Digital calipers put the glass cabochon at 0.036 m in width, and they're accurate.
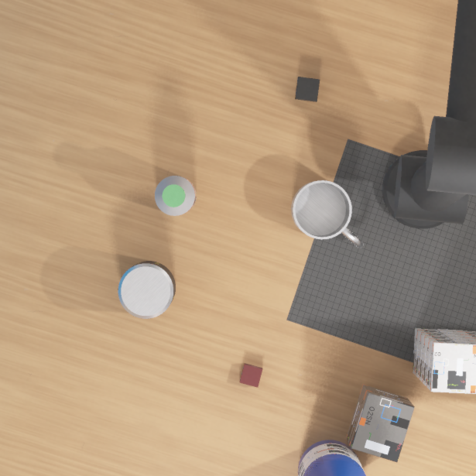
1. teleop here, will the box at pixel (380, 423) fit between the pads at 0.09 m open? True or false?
True
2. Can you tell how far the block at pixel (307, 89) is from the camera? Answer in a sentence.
The depth at the block at pixel (307, 89) is 2.87 m.
